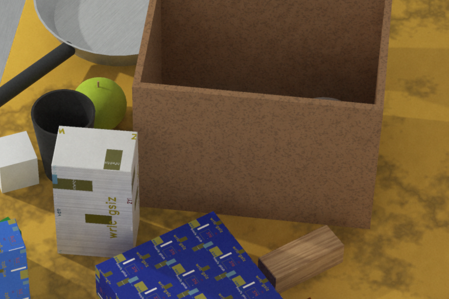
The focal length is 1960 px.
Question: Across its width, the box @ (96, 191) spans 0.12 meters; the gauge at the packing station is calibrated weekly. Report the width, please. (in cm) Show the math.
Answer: Physical span = 12.0 cm (from the question)
There's nothing to calculate: the width is 12.0 cm.
